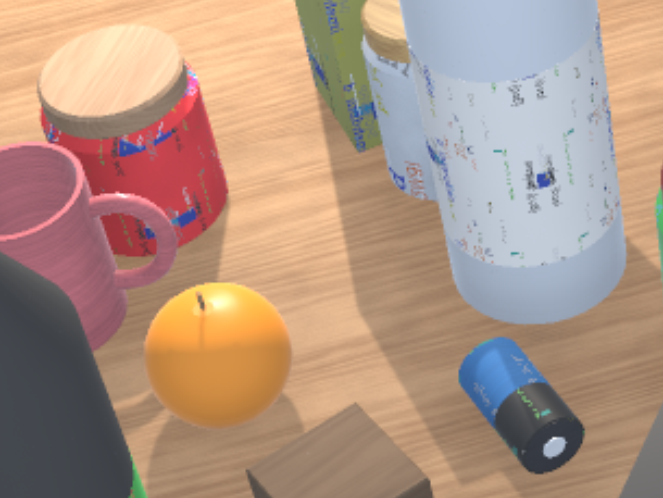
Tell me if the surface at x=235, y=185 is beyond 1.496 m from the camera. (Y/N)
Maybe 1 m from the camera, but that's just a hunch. N
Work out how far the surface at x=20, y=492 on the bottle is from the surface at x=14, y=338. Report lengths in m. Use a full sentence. From the surface at x=20, y=492 on the bottle to the surface at x=14, y=338 it is 0.058 m.
